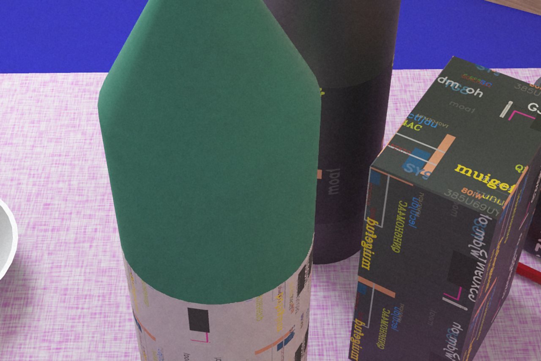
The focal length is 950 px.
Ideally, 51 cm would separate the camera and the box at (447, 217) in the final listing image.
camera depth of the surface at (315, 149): 38 cm
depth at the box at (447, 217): 44 cm
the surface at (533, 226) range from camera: 60 cm
